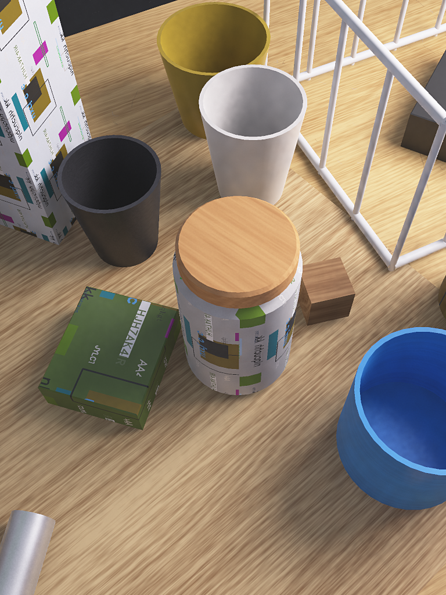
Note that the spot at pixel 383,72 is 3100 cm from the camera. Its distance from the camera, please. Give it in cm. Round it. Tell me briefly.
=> Roughly 61 cm. The 3100 cm figure must have the wrong number or unit.
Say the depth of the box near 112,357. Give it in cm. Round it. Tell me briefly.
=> It's 42 cm away.
